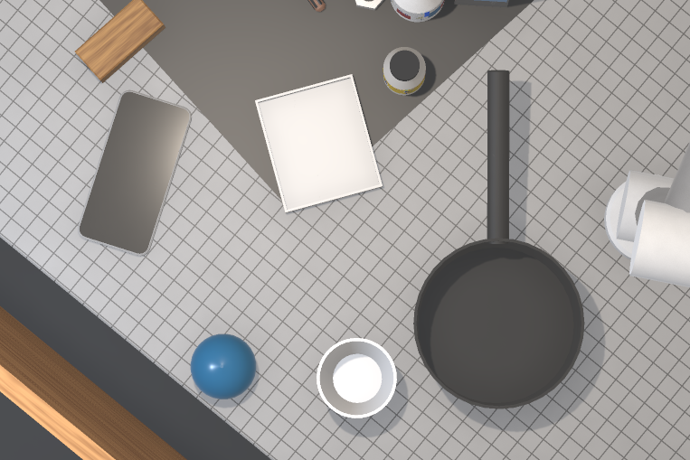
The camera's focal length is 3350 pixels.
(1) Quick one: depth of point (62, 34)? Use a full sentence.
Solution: Point (62, 34) sits 3.44m from the camera.
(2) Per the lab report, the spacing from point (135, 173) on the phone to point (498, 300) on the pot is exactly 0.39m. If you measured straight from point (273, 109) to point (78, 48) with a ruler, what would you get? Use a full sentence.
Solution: Measured point to point, point (273, 109) and point (78, 48) are 0.21m apart.
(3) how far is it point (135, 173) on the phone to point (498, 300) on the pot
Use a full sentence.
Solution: The segment joining point (135, 173) on the phone and point (498, 300) on the pot has a length of 0.39m.
